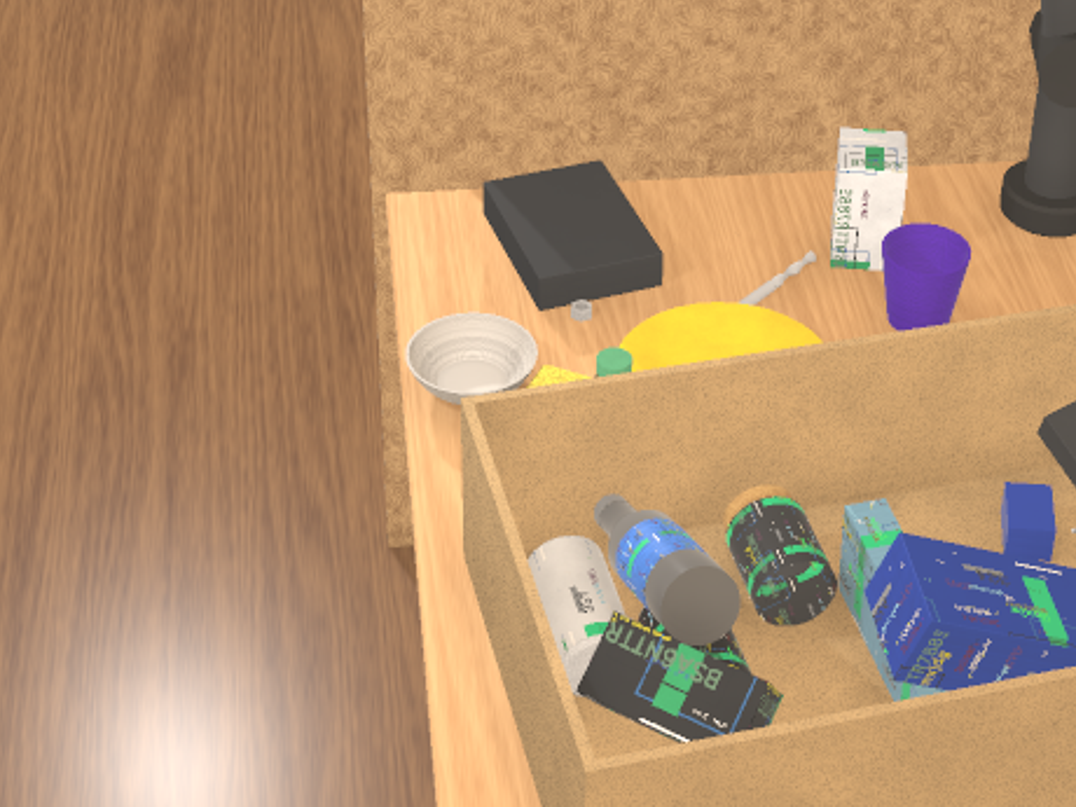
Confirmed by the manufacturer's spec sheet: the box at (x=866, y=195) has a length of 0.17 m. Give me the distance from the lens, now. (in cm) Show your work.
Actual span = 17.0 cm (from the question)
Opposite edges: (863, 267), (875, 130)
Span in pixels = √((875 - 863)² + (267 - 130)²) = 138 px
Focal length ≈ 2390 px
Distance from the camera = focal length × actual span / span in pixels = 2390 × 17.0 / 138 = 294.4 cm
